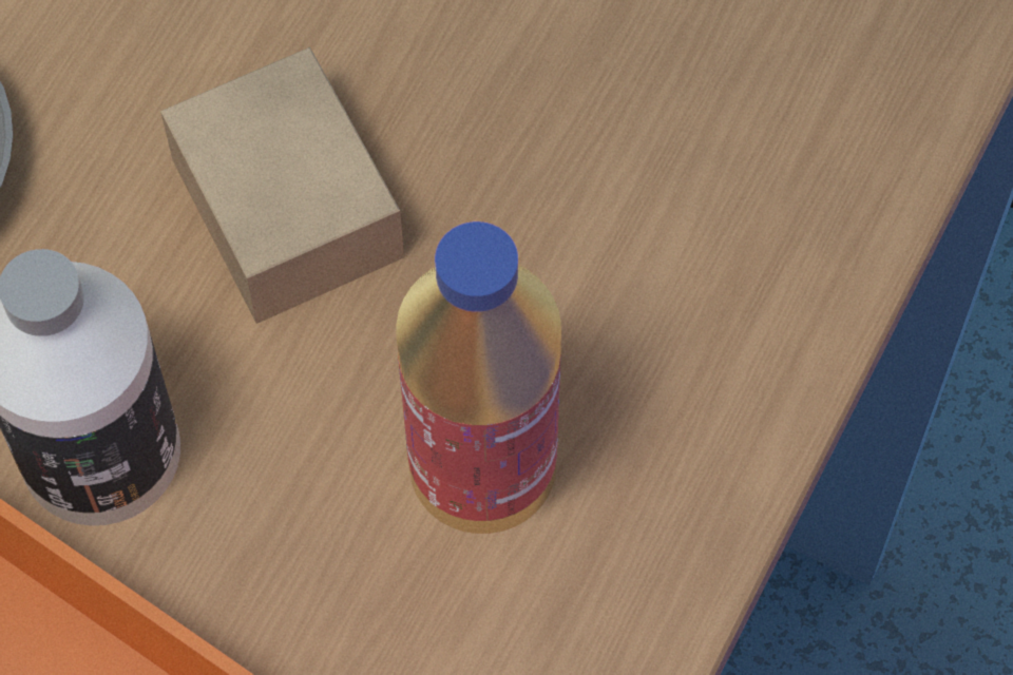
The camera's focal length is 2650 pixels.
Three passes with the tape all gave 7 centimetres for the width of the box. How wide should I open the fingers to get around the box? 7 centimetres
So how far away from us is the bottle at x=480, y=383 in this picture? roughly 89 centimetres
